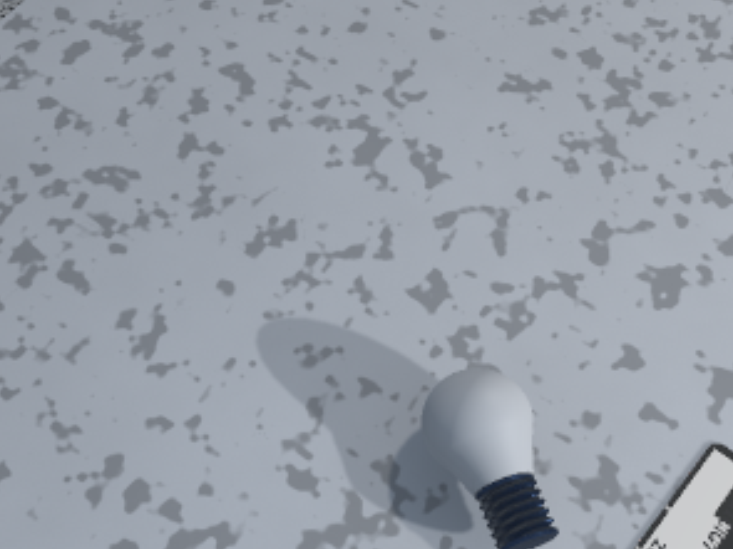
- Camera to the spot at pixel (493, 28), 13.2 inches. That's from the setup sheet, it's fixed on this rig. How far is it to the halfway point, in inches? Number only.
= 6.6
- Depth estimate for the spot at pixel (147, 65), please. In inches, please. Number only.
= 12.4
